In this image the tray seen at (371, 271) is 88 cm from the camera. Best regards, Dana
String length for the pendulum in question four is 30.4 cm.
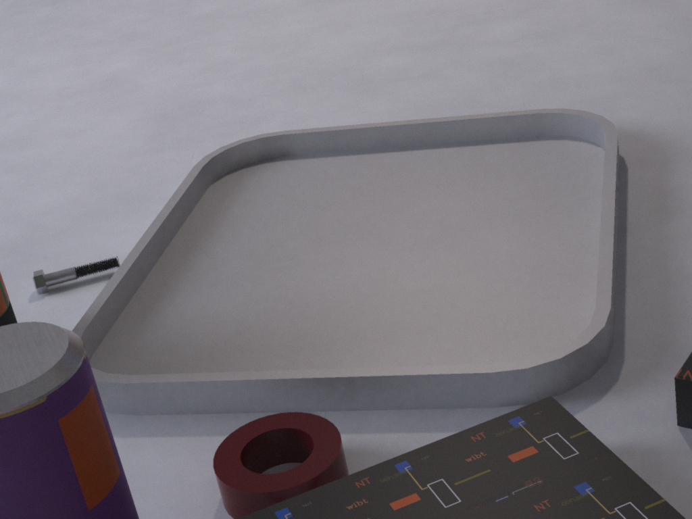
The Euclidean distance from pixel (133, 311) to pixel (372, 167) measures 26.2 cm.
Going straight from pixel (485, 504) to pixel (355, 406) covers 15.9 cm.
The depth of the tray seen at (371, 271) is 88 cm.
